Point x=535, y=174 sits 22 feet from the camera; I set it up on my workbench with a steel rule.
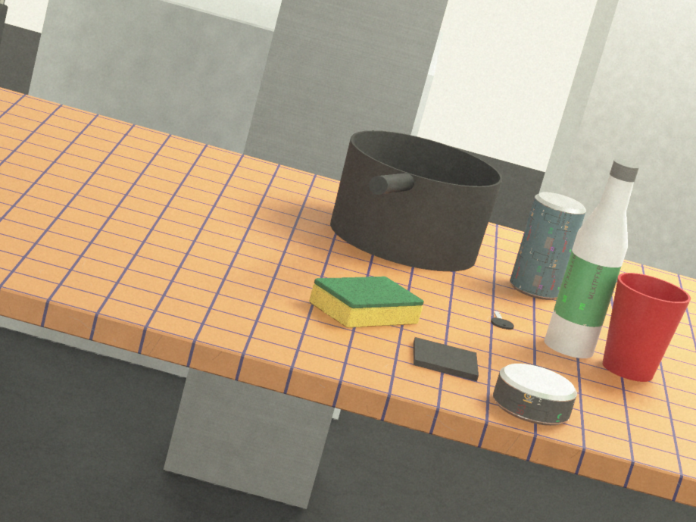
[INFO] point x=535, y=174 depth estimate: 22 feet.
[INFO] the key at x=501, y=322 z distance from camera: 7.6 feet.
